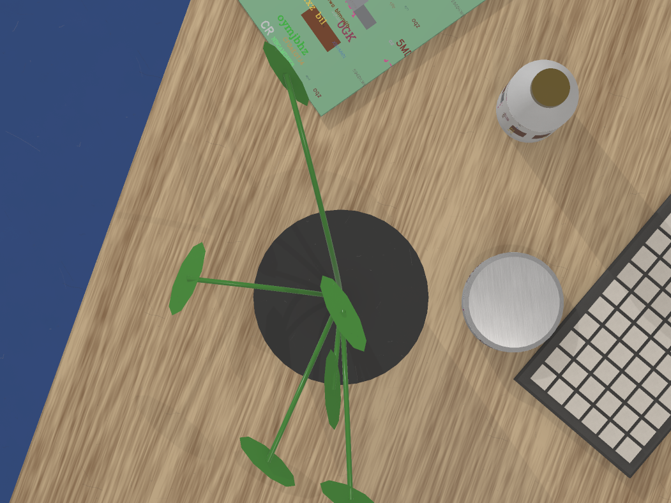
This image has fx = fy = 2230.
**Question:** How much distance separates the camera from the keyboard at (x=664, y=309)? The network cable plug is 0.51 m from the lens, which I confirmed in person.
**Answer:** About 1.91 m from the camera.

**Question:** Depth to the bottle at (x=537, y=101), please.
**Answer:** Estimated at 1.75 m.

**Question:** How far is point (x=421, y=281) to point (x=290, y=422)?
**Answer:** ~0.2 m

